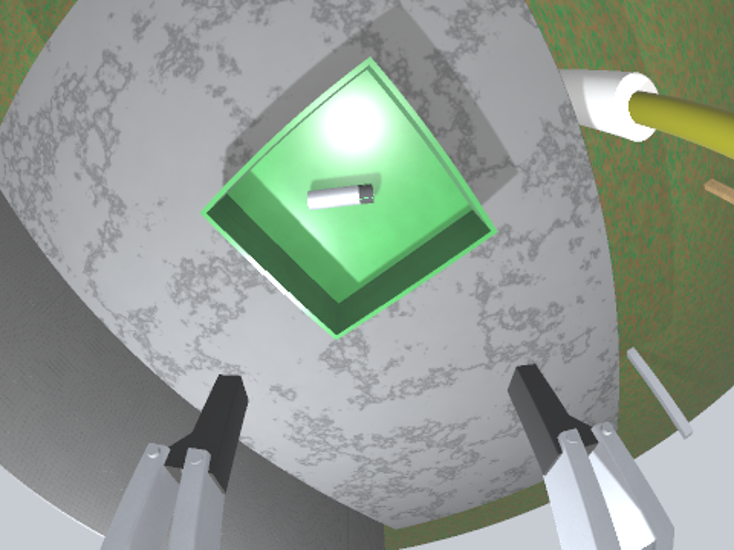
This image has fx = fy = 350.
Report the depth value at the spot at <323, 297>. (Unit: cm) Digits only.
42.2
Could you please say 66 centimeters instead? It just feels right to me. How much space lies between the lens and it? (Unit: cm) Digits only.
42.2
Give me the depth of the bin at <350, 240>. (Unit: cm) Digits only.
40.3
